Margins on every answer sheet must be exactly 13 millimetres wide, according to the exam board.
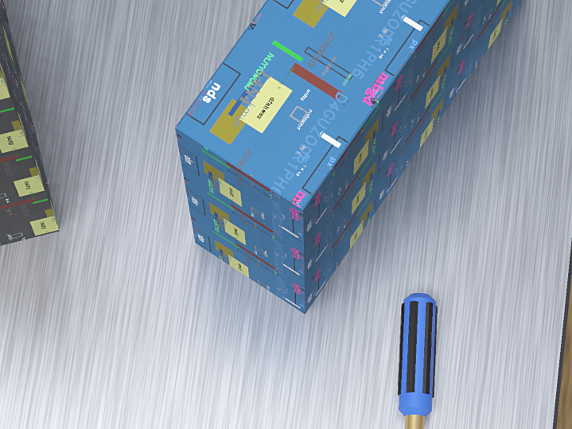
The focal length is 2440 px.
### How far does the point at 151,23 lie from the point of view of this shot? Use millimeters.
about 1223 millimetres

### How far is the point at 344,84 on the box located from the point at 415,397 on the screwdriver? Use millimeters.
about 195 millimetres

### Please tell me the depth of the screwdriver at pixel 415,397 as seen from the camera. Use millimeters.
about 1151 millimetres

